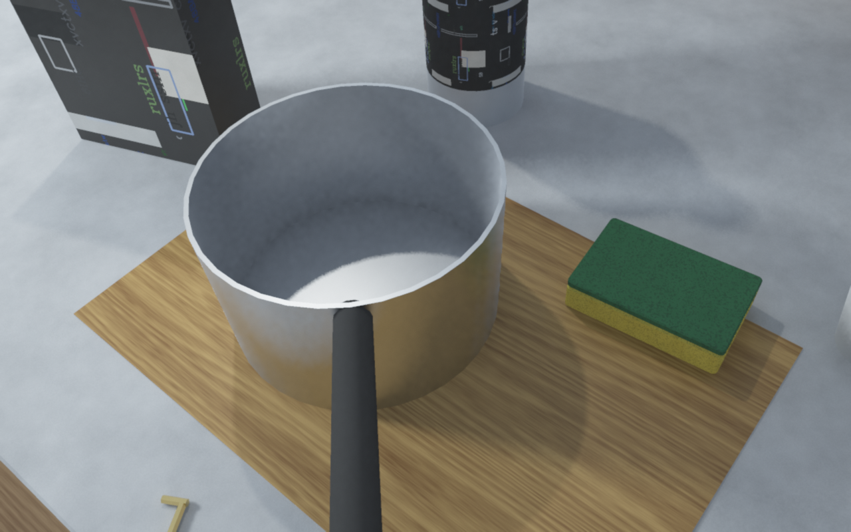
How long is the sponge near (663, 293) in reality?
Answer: 111 millimeters
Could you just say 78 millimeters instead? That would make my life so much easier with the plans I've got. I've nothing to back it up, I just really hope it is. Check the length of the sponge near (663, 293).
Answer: 111 millimeters
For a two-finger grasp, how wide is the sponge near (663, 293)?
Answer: 76 millimeters
